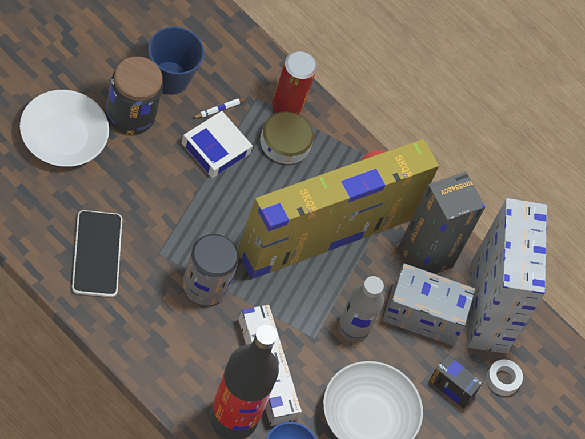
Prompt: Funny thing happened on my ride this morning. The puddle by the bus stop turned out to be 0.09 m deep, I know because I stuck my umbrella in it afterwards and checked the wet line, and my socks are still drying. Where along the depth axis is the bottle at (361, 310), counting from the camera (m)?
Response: 3.24 m, roughly.

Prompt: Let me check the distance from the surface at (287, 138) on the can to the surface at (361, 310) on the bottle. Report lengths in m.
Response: Estimated: 0.36 m.

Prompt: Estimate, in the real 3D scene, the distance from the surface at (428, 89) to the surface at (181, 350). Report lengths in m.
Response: Straight line: 1.29 m.

